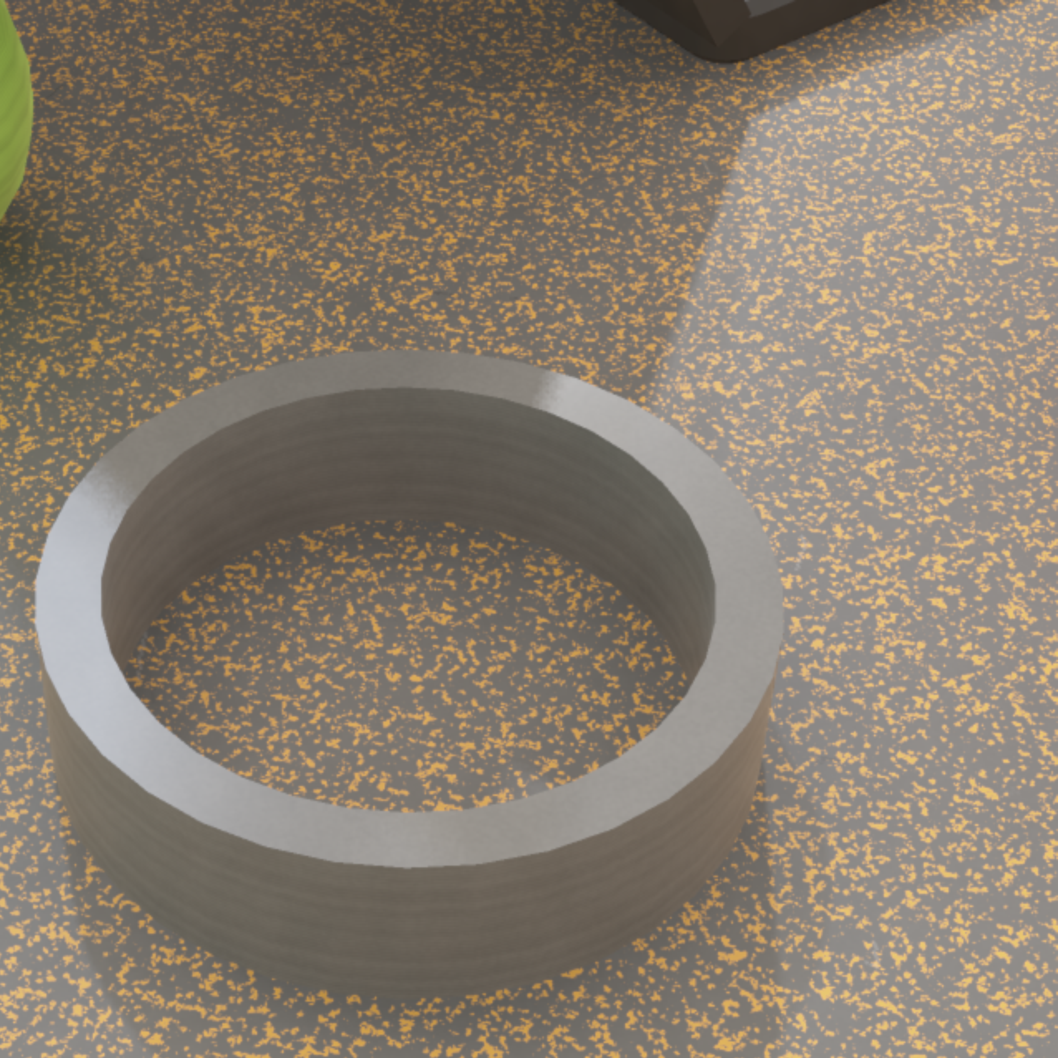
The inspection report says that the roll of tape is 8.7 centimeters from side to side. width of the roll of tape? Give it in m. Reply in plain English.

The width across the roll of tape works out to 0.087m.

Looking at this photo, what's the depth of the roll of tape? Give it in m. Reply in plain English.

The camera is separated from the roll of tape by 0.282m.

